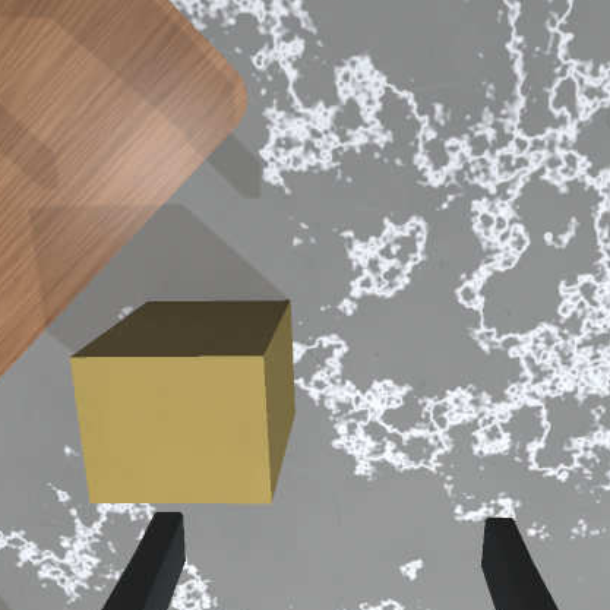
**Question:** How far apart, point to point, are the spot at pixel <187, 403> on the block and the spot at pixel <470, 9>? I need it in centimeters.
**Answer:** about 18.4 cm

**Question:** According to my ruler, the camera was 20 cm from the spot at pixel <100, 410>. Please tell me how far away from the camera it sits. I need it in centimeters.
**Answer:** 20 cm

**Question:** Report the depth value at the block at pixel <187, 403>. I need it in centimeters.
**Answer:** about 19.6 cm

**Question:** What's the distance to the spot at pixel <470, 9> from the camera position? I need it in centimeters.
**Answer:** about 22.3 cm

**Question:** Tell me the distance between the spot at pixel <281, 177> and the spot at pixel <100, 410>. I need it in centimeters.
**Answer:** about 11 cm

